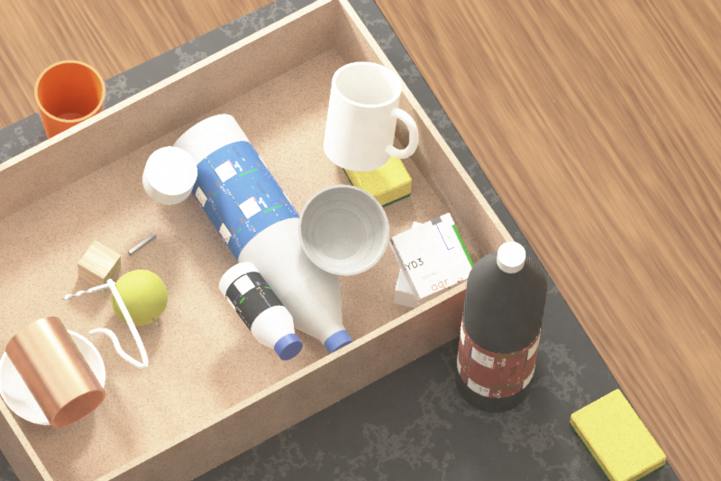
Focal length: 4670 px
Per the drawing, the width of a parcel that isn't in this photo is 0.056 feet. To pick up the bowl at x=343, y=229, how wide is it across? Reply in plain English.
Measured across, the bowl at x=343, y=229 comes to 0.3 feet.
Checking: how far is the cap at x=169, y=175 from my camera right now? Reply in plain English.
The distance from the camera to the cap at x=169, y=175 is 17.4 feet.
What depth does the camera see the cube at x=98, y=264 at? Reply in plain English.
The cube at x=98, y=264 is at a depth of 17.5 feet.
